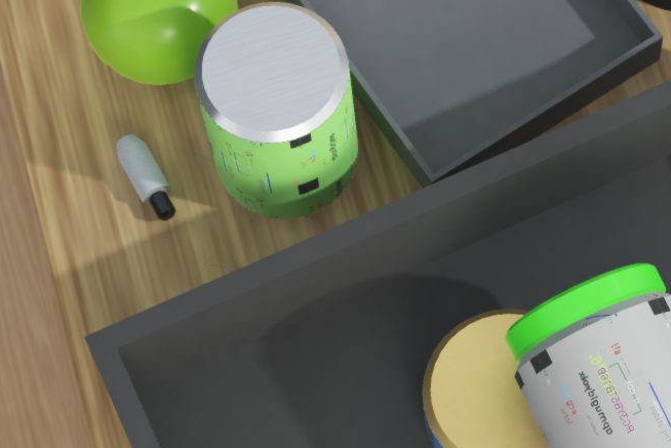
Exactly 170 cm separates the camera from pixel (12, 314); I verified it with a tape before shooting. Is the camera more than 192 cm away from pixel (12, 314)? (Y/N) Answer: N
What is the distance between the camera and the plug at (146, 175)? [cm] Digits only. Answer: 109
